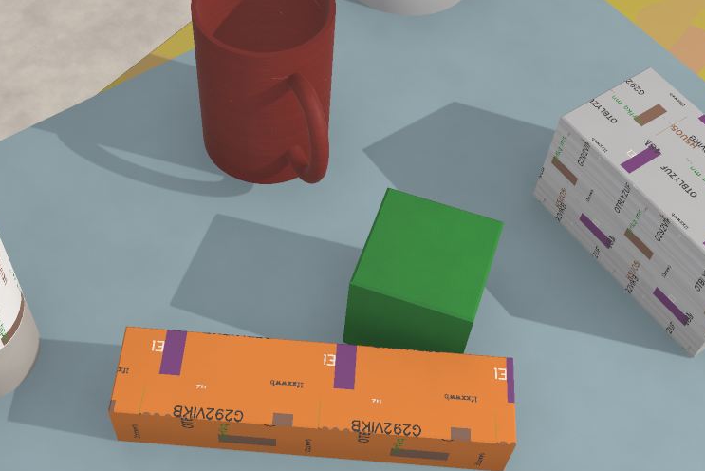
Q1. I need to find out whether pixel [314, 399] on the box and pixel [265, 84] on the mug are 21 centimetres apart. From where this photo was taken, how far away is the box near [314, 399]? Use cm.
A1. 47.6 centimetres.

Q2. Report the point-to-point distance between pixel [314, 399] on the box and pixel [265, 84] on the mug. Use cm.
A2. 16.6 centimetres.

